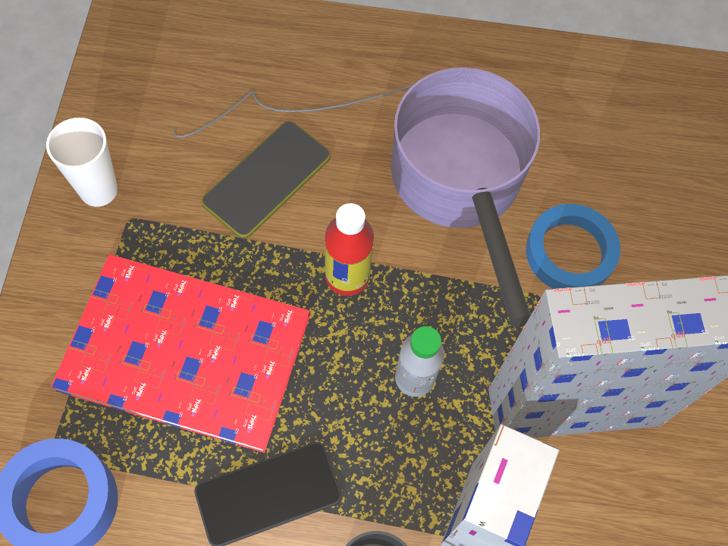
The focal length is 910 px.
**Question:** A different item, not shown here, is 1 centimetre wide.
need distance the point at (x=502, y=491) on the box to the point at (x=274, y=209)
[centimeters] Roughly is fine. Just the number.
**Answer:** 46

